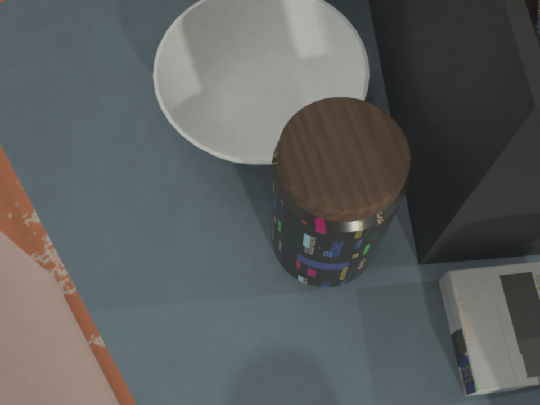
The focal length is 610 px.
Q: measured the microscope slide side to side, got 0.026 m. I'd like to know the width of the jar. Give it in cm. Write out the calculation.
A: Distance from the camera ≈ 35.1 cm
Opposite edges: (271, 192), (405, 192)
Span in pixels = 405 - 271 = 134 px
Actual span = distance from the camera · span in pixels / focal length = 35.1 · 134 / 610 = 7.7 cm
